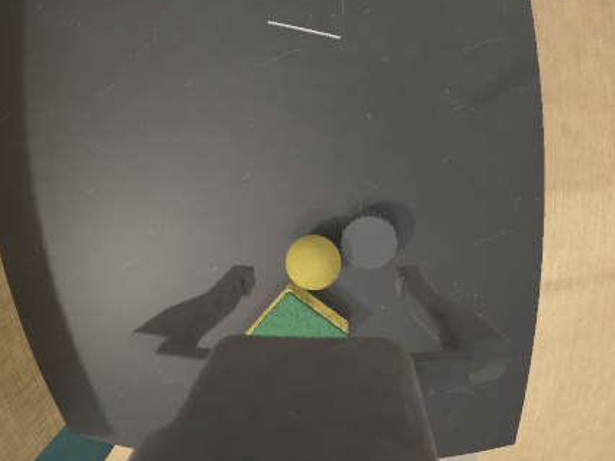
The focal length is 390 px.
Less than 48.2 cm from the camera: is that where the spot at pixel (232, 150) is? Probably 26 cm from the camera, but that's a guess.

yes

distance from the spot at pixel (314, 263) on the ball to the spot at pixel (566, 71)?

129.2 cm

